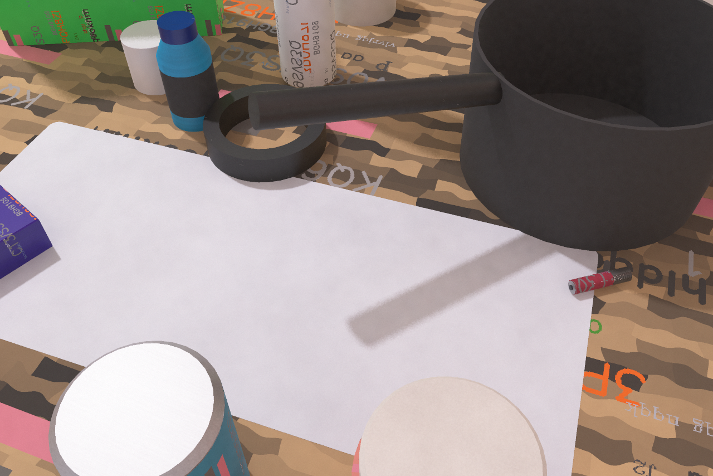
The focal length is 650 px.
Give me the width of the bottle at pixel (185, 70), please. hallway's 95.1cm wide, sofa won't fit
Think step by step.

Distance ~ 54.1 cm
Edge pixels: (161, 77), (213, 64)
Apparent size = sqrt((213 - 161)**2 + (77 - 64)**2) = 54 px
Actual size = distance * apparent size / focal length = 54.1 * 54 / 650 = 4.5 cm
